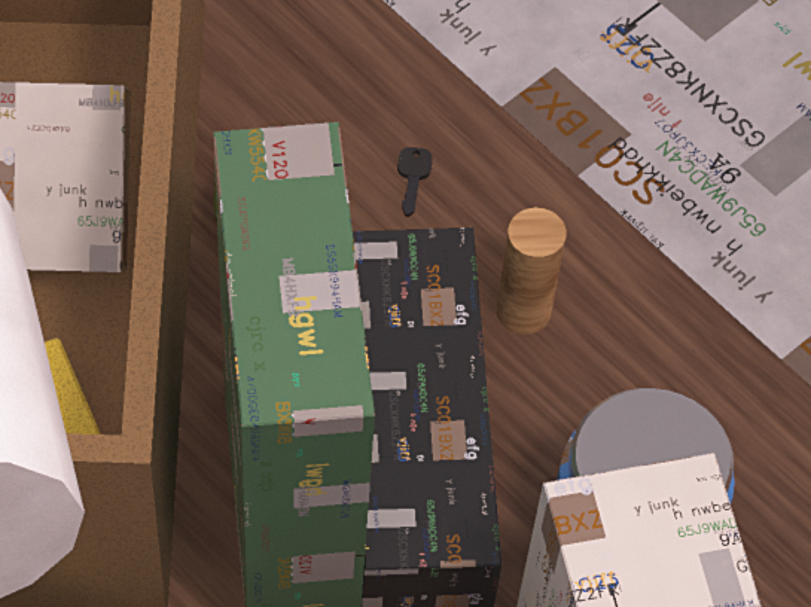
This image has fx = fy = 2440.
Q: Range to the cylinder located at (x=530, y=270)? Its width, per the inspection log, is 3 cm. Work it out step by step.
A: Real size = 3.0 cm (from the question)
Opposite edges: (503, 266), (556, 275)
Apparent size = sqrt((556 - 503)**2 + (275 - 266)**2) = 54 px
Distance = focal length * real size / apparent size = 2440 * 3.0 / 54 = 135.6 cm
